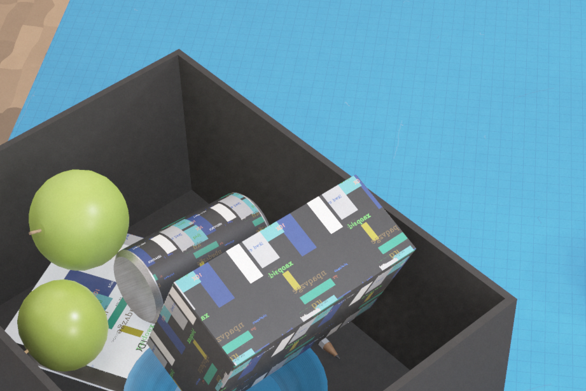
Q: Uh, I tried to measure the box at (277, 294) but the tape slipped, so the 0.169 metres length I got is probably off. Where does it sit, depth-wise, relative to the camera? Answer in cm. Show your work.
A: Real span ≈ 20.1 cm
Edges: (164, 366), (390, 216)
Span in the image = √((390 - 164)² + (366 - 216)²) = 271 px
Focal length ≈ 1340 px
Depth = focal length × real span / span in the image = 1340 × 20.1 / 271 = 99.4 cm
